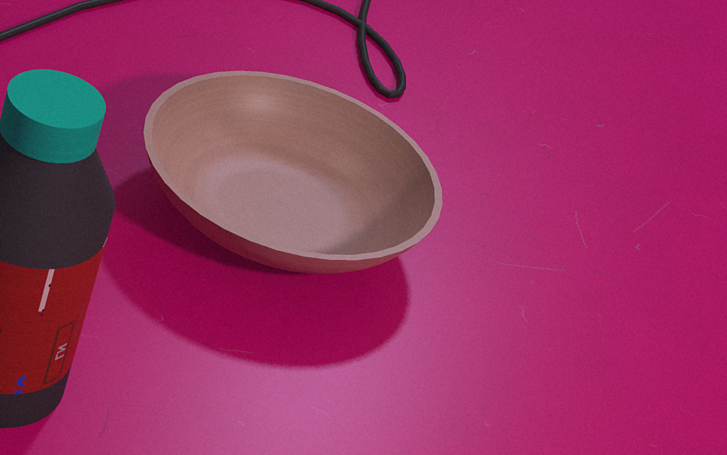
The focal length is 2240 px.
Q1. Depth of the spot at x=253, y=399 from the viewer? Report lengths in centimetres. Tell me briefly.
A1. I'd estimate 76.5 centimeters.

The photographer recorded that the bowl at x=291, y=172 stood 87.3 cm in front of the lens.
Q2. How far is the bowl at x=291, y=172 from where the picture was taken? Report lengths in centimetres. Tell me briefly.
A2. The depth is 87.3 centimeters.

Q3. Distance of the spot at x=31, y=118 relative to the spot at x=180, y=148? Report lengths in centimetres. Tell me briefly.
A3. 19.2 centimeters

